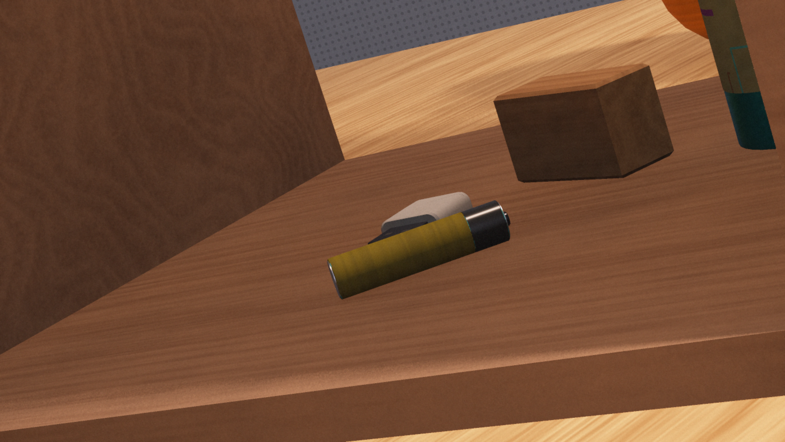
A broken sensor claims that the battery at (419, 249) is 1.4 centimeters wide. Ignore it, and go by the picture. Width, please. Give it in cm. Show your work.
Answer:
Distance from the camera ≈ 39.1 cm
Opposite edges: (413, 229), (427, 268)
Apparent span = √((427 - 413)² + (268 - 229)²) = 41 px
Focal length ≈ 1620 px
Actual span = distance from the camera · apparent span / focal length = 39.1 · 41 / 1620 = 1.0 cm
